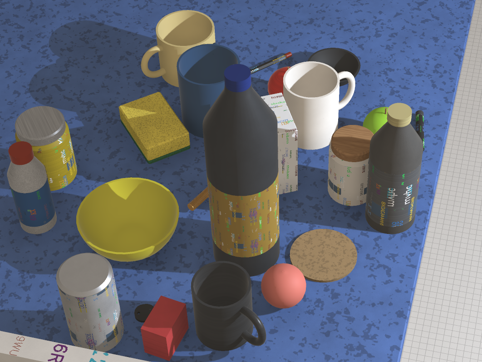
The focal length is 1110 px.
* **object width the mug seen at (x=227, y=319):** 7 cm
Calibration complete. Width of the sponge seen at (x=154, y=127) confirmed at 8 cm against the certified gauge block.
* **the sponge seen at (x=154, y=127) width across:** 8 cm
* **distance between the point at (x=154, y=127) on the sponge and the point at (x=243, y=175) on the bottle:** 36 cm
